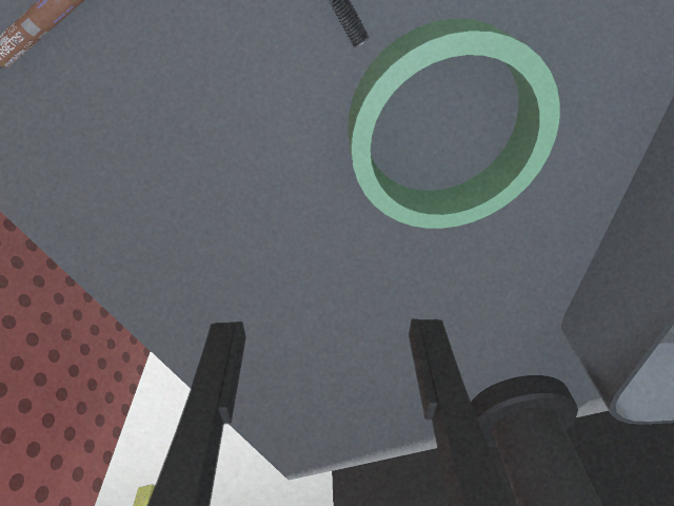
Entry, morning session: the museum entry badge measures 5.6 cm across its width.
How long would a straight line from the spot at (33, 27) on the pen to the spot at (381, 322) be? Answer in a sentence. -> The 3D distance between the spot at (33, 27) on the pen and the spot at (381, 322) comes to 24.5 cm.
